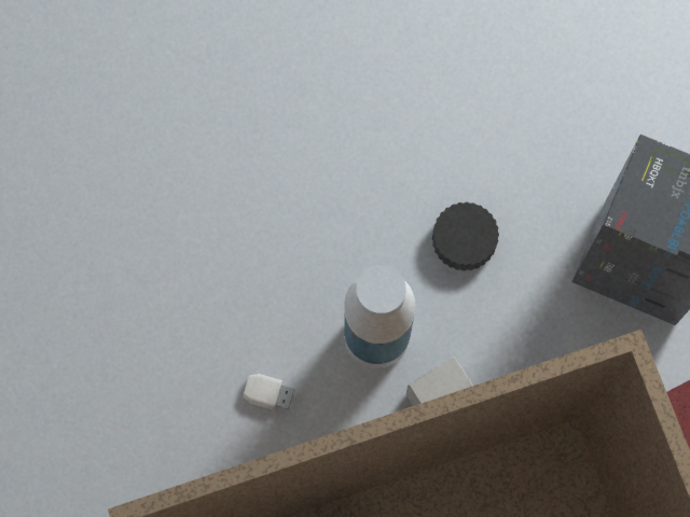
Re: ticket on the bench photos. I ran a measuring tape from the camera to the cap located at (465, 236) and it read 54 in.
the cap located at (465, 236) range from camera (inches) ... 54
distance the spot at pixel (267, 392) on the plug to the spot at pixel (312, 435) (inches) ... 2.1
